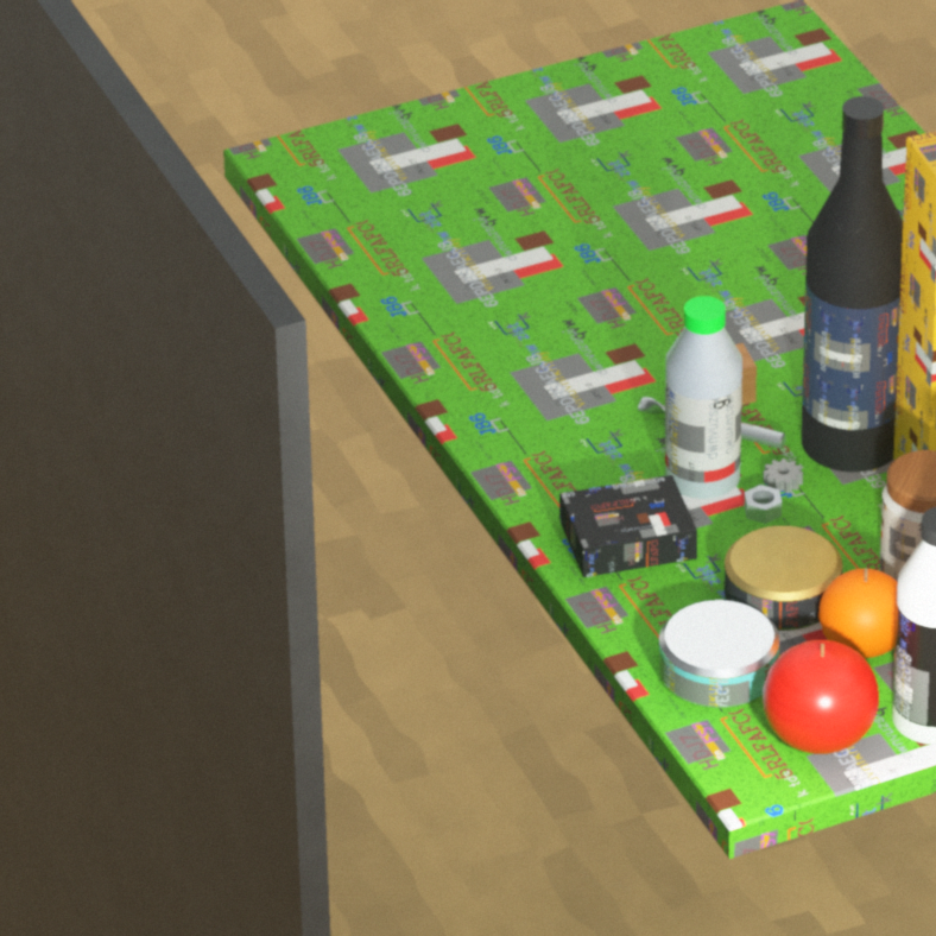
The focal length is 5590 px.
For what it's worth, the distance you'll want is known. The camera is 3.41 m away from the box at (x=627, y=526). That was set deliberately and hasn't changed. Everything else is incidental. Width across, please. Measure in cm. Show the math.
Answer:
Distance = 341.0 cm (your figure)
Edges: (566, 536), (690, 515)
Apparent size = sqrt((690 - 566)**2 + (536 - 515)**2) = 126 px
Physical size = distance * apparent size / focal length = 341.0 * 126 / 5590 = 7.7 cm
